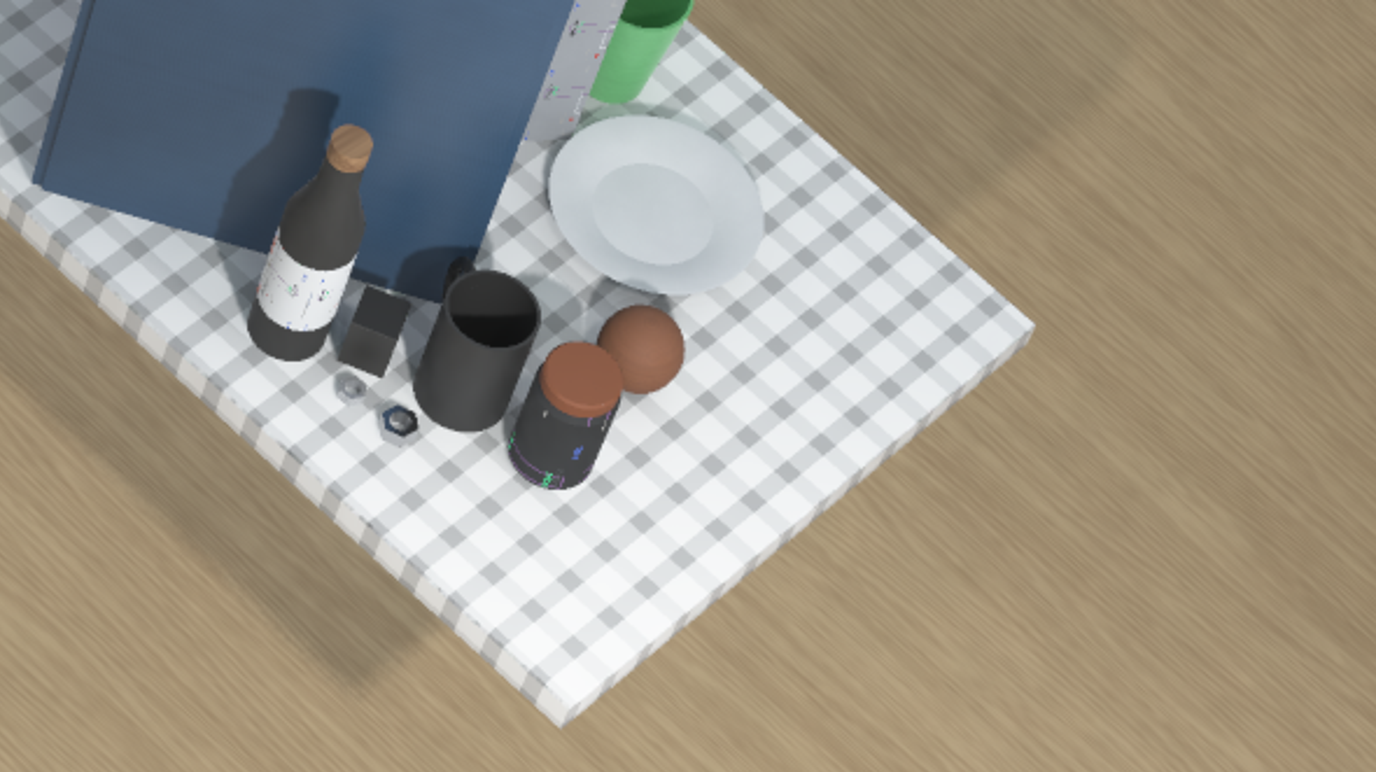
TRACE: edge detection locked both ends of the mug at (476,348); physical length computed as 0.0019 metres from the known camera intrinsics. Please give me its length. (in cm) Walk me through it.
0.0019 metres can't be right, so I'll go by the picture.
Distance from the camera: about 464.2 cm
Edge pixels: (443, 424), (504, 273)
Apparent size = sqrt((504 - 443)^2 + (424 - 273)^2) = 163 px
Focal length: about 6320 px
Actual size = distance from the camera * apparent size / focal length = 464.2 * 163 / 6320 = 12.0 cm
